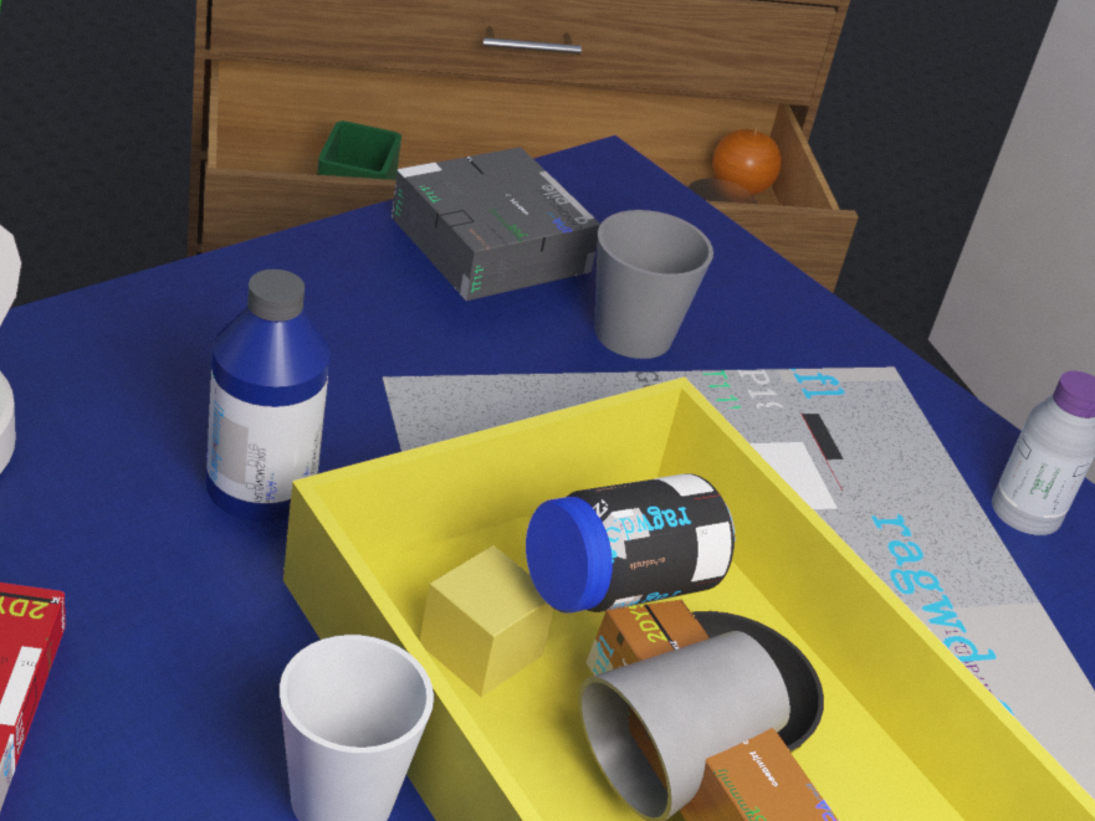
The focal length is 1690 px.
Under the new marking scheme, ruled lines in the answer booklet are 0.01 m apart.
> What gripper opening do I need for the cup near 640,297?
0.069 m
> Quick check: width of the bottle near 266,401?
0.063 m
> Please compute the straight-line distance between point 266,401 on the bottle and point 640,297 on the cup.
0.301 m
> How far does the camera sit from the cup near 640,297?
1.114 m
